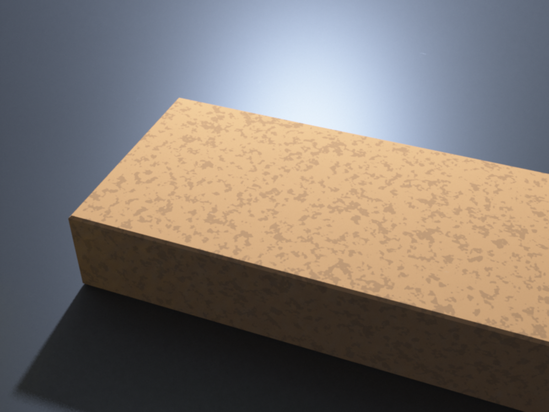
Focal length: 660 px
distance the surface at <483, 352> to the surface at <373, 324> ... 0.029m
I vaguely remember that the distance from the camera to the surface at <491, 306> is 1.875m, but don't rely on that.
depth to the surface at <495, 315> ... 0.17m
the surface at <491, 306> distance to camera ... 0.172m
